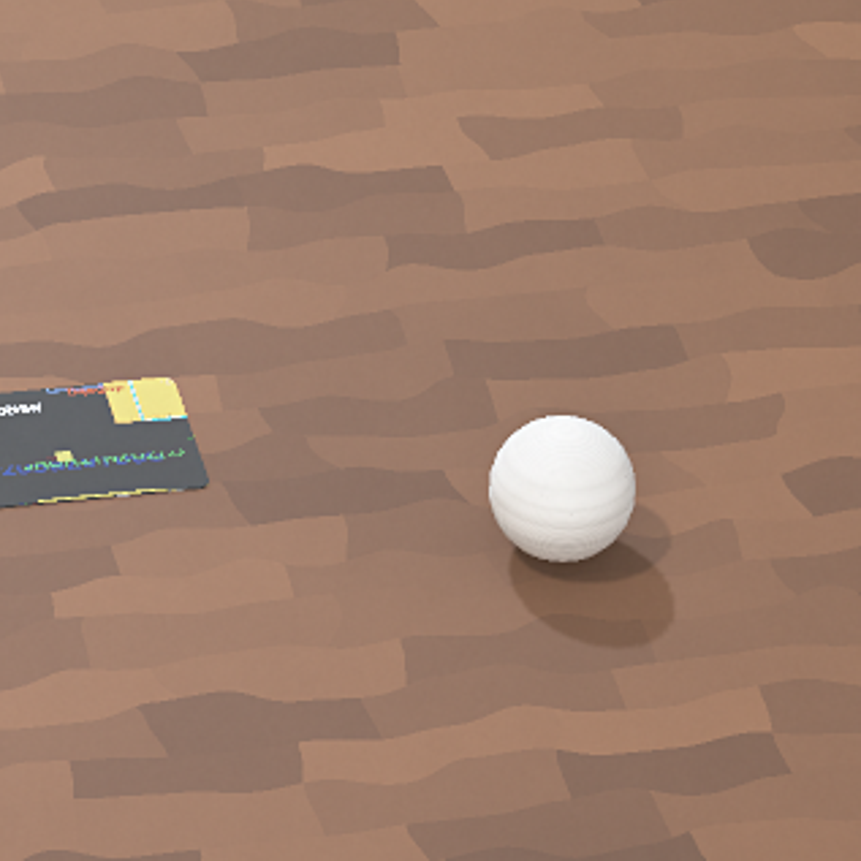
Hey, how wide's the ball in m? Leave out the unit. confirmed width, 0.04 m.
0.04
